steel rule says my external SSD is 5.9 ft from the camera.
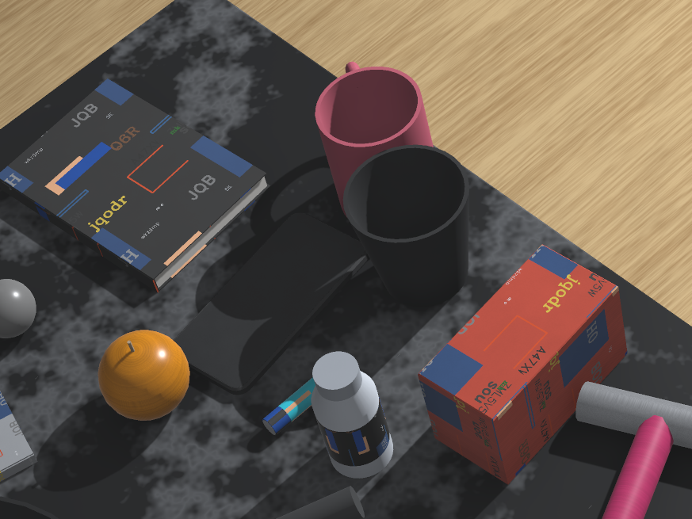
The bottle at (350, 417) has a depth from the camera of 4.4 ft.
